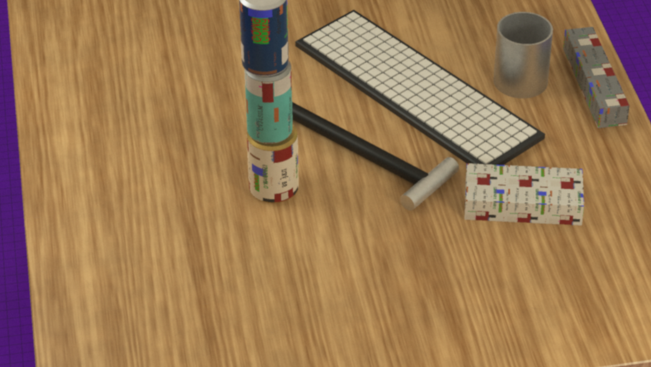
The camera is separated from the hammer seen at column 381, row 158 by 274cm.
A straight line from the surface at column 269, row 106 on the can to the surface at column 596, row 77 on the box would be 58cm long.
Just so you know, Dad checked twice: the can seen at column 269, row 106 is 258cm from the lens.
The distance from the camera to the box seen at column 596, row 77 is 286cm.
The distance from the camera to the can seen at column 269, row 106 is 258cm.
